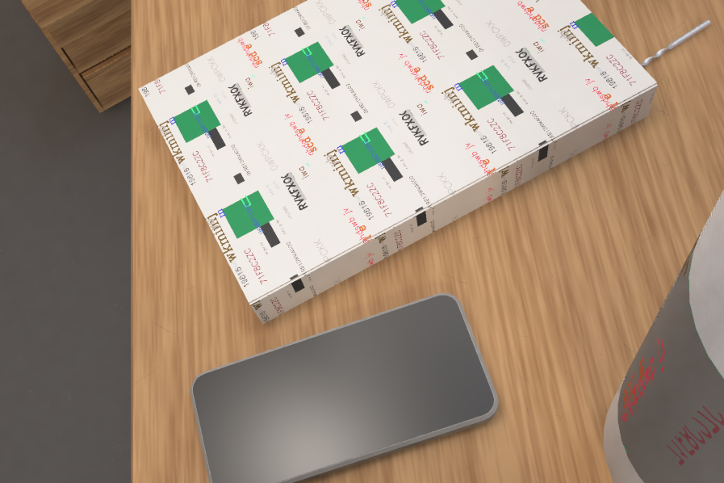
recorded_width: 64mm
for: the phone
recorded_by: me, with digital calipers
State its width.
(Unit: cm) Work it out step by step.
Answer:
True size = 6.4 cm (given)
Answer: 6.4 cm
